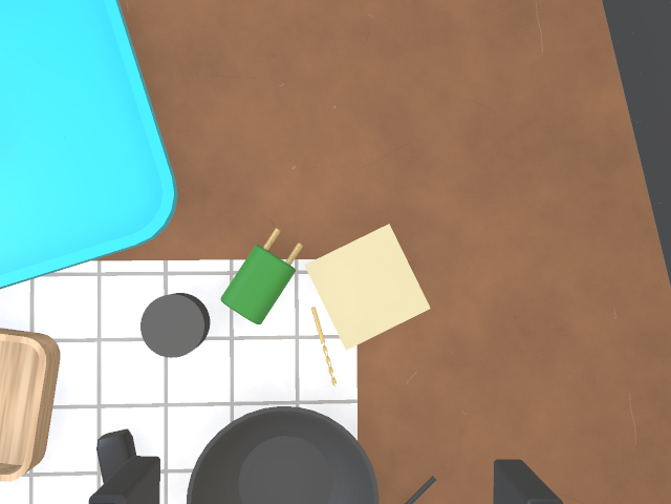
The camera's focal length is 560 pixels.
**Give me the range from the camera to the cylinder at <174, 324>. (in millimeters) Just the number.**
381

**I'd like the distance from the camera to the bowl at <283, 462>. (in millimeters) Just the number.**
400

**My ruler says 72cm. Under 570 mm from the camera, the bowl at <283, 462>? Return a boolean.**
False

